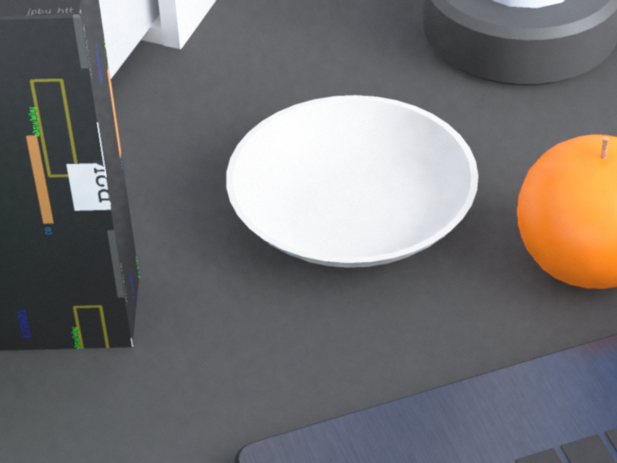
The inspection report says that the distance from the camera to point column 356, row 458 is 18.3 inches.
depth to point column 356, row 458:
18.3 inches
